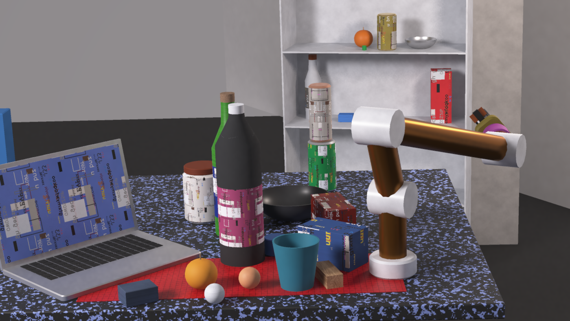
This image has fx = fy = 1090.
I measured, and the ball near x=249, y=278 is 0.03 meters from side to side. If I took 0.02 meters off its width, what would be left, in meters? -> 0.01 meters.
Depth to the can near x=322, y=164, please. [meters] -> Approximately 1.97 meters.
